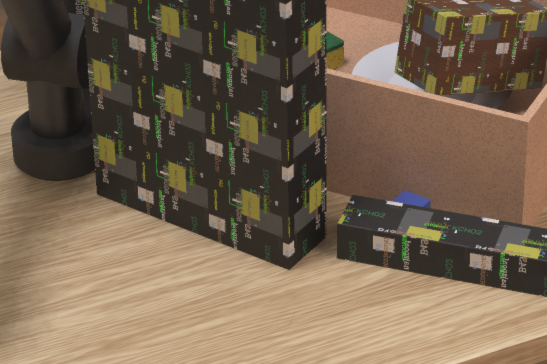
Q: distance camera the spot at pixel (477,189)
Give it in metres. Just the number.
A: 1.78
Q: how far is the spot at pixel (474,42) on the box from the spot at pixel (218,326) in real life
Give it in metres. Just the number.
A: 0.38
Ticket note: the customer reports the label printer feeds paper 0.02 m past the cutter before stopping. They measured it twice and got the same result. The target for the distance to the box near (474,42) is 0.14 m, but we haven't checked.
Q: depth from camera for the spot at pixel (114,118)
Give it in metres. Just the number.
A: 1.8
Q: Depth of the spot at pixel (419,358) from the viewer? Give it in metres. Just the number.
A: 1.66
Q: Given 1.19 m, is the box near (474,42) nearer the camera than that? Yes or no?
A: no
